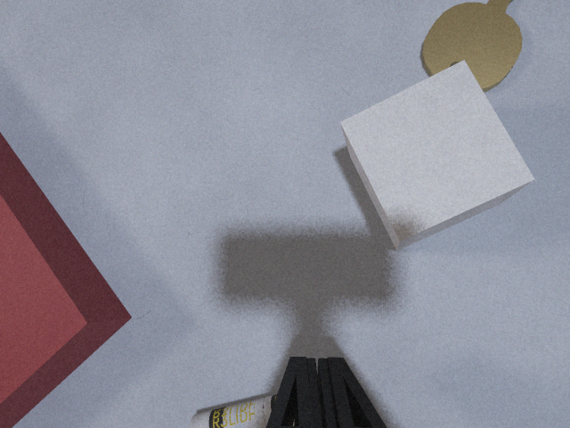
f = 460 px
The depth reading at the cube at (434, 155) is 112 millimetres.
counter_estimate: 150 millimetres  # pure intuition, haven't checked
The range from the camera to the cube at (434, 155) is 112 millimetres.
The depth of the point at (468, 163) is 110 millimetres.
